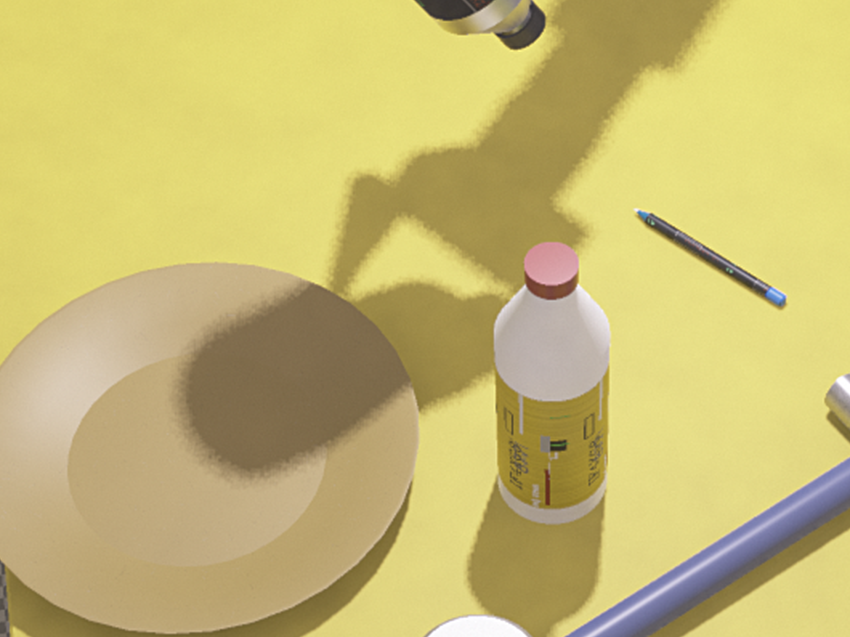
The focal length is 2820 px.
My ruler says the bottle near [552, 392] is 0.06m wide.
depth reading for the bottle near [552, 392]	1.49m.
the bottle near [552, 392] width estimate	0.06m.
